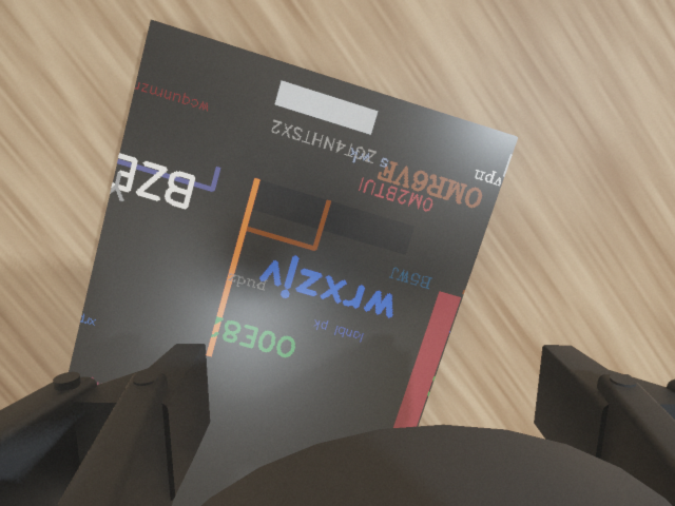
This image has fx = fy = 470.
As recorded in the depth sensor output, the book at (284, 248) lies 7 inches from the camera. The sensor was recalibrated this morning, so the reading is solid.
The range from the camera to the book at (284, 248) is 7 inches.
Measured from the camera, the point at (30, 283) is 7 inches away.
